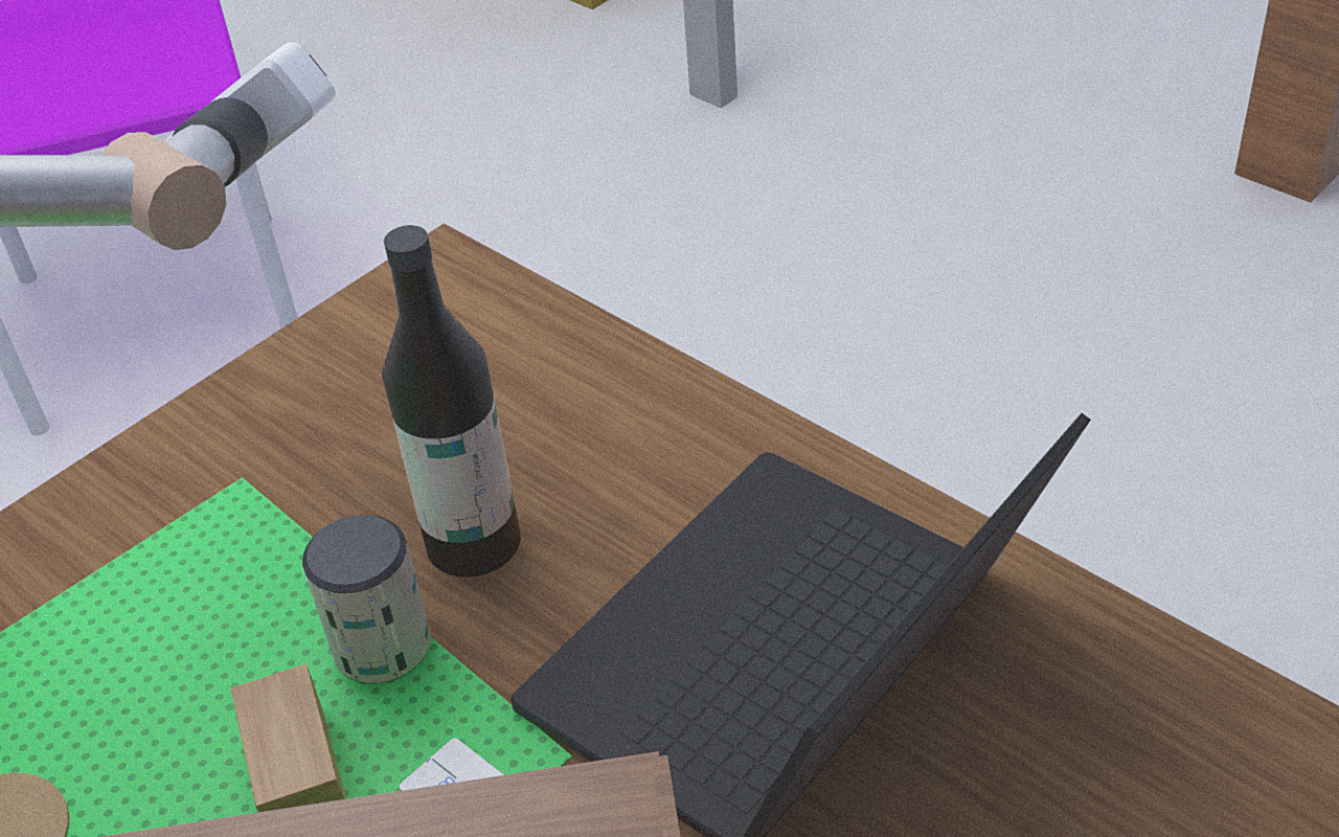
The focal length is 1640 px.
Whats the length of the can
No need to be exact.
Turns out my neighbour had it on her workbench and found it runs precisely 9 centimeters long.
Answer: 9 centimeters
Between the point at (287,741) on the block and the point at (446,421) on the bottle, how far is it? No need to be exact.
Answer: 18 centimeters
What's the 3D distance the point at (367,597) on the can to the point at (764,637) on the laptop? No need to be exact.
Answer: 21 centimeters
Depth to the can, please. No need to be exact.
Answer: 82 centimeters
